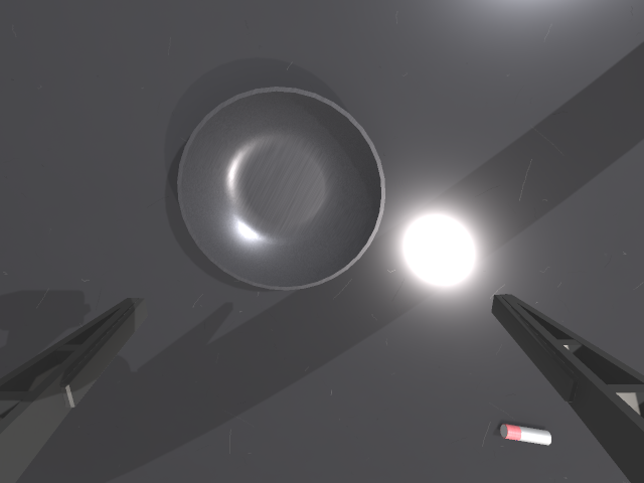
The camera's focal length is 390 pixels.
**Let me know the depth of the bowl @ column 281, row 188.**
Roughly 0.329 m.

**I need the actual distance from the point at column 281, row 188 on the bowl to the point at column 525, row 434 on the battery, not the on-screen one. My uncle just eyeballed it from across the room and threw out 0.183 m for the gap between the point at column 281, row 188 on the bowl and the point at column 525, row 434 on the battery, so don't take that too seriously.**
Close to 0.364 m.

